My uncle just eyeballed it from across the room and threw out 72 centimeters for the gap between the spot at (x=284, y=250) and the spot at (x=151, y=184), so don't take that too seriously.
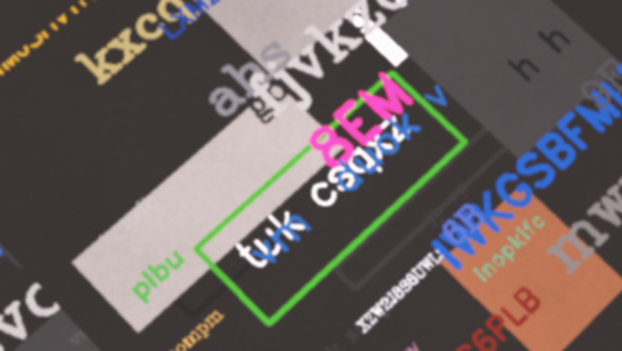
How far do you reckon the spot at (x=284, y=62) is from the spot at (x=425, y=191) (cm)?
2.9 centimeters.

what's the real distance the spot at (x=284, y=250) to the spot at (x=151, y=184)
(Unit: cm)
2.2 centimeters.

